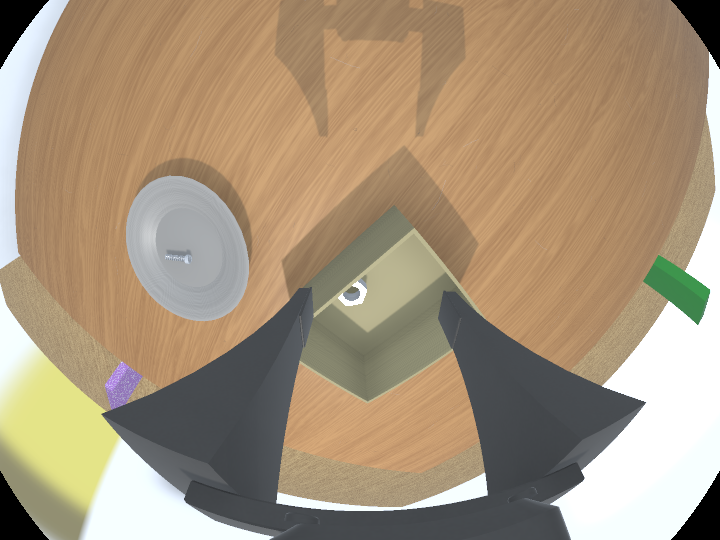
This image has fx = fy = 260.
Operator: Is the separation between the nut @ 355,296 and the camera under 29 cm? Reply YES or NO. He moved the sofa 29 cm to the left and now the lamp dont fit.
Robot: YES.
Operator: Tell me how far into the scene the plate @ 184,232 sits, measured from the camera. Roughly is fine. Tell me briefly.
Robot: Roughly 21 cm.
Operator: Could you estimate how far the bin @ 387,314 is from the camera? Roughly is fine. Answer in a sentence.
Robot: I'd estimate 27 cm.
